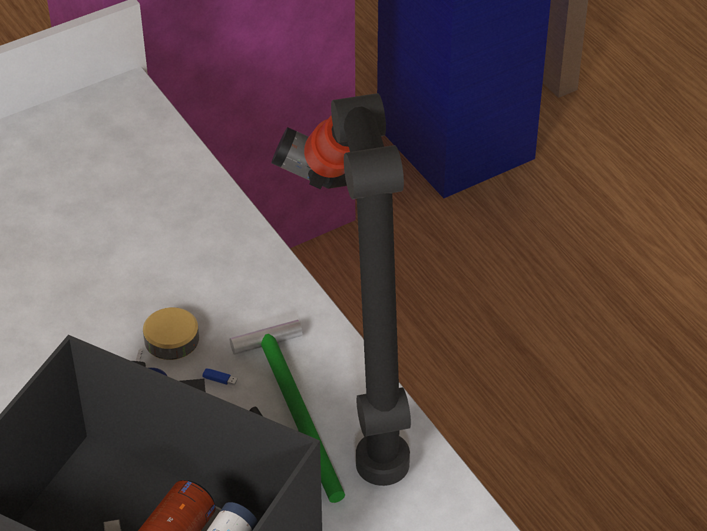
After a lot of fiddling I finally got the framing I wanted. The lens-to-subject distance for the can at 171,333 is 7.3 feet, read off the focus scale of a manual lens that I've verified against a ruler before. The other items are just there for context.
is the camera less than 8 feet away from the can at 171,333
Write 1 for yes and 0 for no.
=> 1
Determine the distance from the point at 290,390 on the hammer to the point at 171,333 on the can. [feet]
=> 0.6
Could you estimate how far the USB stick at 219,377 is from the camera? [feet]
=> 7.2
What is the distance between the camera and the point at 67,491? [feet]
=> 6.8
